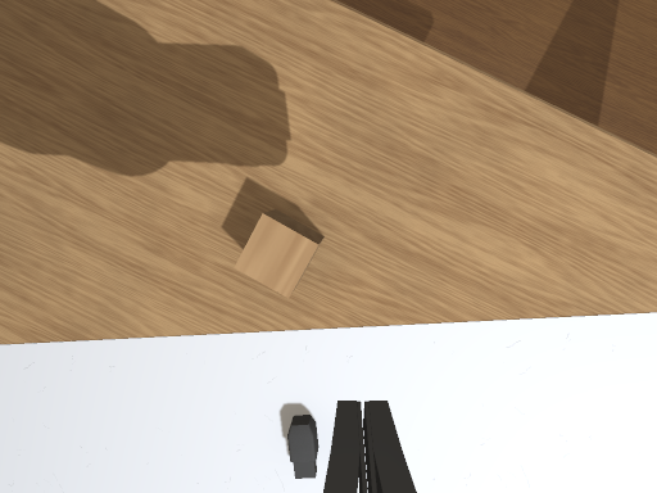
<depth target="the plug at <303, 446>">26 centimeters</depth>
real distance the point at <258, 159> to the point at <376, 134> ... 6.9 centimeters.
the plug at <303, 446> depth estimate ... 26 centimeters.
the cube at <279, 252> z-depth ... 22.7 centimeters.
